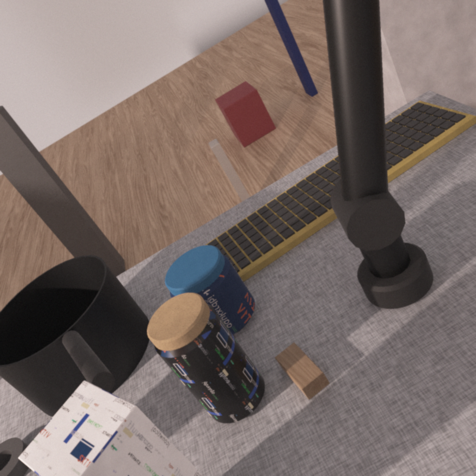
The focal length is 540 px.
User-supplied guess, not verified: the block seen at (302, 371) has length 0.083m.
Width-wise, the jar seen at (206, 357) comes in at 0.068m.
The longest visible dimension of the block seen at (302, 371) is 0.061m.
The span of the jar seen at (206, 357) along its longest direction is 0.147m.
